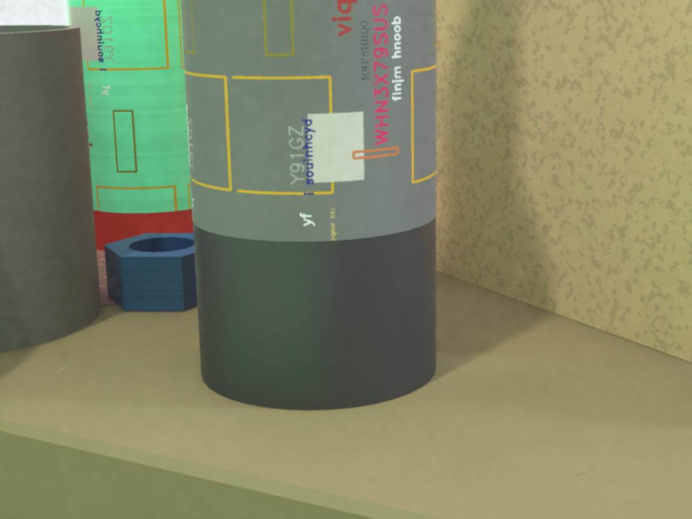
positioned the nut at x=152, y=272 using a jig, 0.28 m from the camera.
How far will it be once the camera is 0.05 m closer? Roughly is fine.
It works out to 0.23 m.
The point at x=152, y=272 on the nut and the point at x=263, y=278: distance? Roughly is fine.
The segment joining the point at x=152, y=272 on the nut and the point at x=263, y=278 has a length of 0.08 m.
